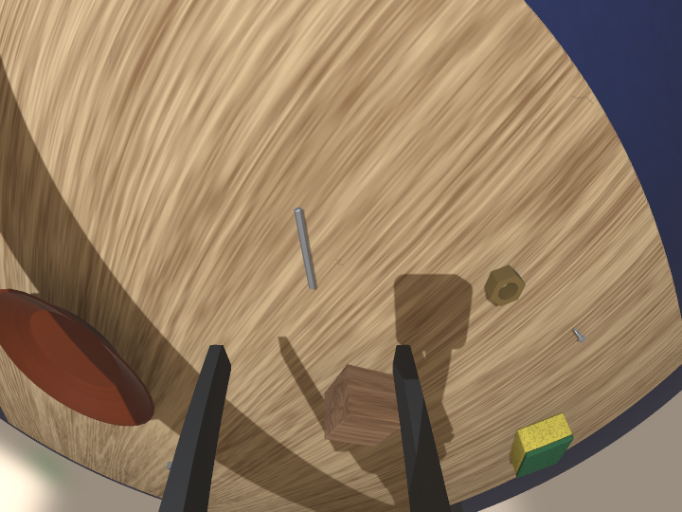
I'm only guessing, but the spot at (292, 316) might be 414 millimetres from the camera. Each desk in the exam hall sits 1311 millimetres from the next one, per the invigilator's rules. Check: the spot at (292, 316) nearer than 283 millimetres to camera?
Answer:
yes
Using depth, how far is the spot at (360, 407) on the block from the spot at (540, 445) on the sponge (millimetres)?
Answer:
That's roughly 243 millimetres.
